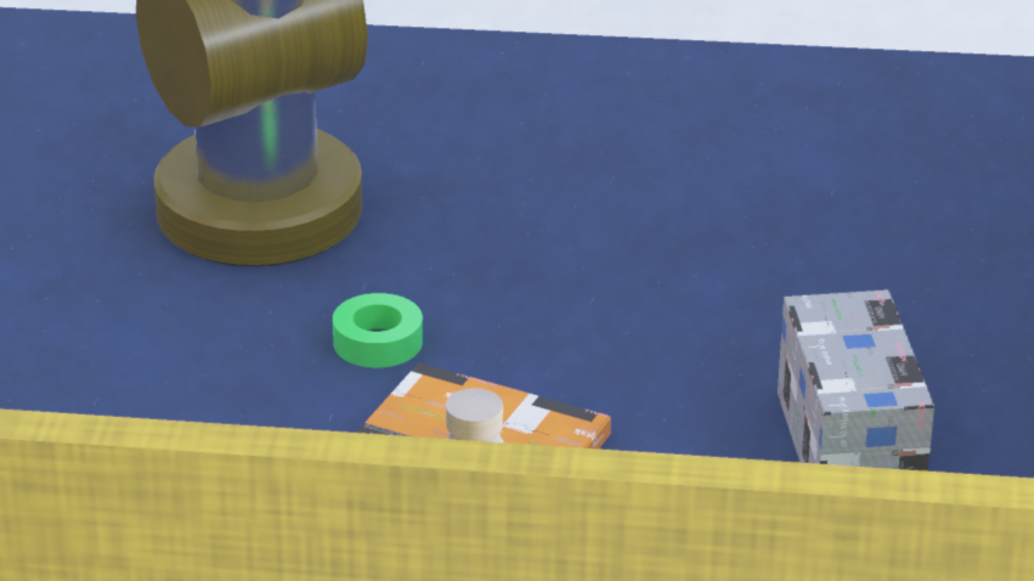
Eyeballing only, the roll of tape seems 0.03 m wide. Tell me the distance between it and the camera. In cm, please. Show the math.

True size ≈ 5.6 cm
Edges: (333, 330), (421, 330)
Size in the image = 421 - 333 = 88 px
Focal length ≈ 3330 px
Depth = focal length × true size / size in the image = 3330 × 5.6 / 88 = 211.9 cm
